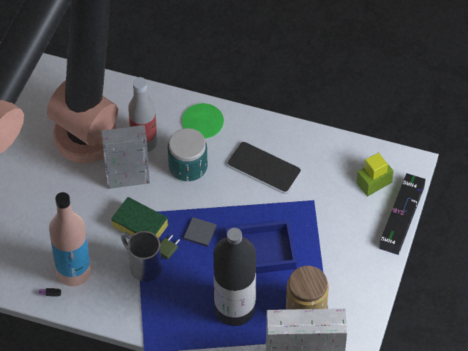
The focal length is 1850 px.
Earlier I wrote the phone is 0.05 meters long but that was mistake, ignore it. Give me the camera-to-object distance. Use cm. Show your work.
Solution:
Physical size ≈ 15.9 cm
Endpoints: (233, 153), (295, 182)
Size in the image = sqrt((295 - 233)^2 + (182 - 153)^2) = 68 px
Distance from the camera = focal length * physical size / size in the image = 1850 * 15.9 / 68 = 432.6 cm
